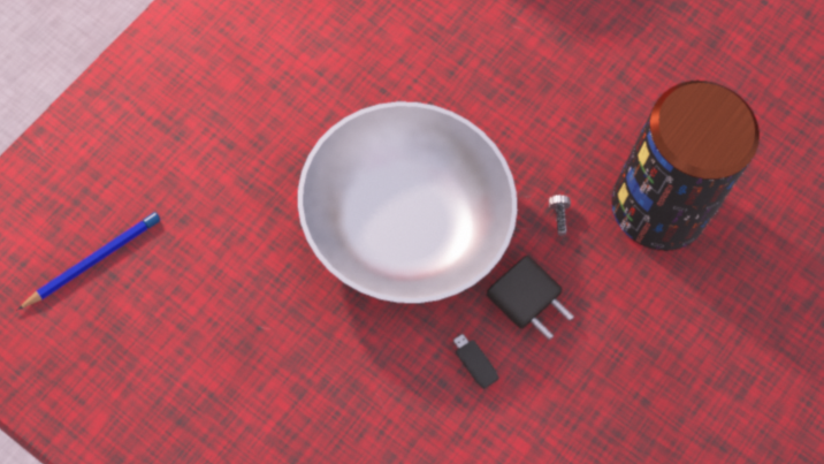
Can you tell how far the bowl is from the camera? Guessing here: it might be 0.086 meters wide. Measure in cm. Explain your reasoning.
Real span ≈ 14.0 cm
Opposite edges: (298, 202), (516, 202)
Span in pixels = 516 - 298 = 218 px
Focal length ≈ 1440 px
Distance = focal length * real span / span in pixels = 1440 * 14.0 / 218 = 92.5 cm
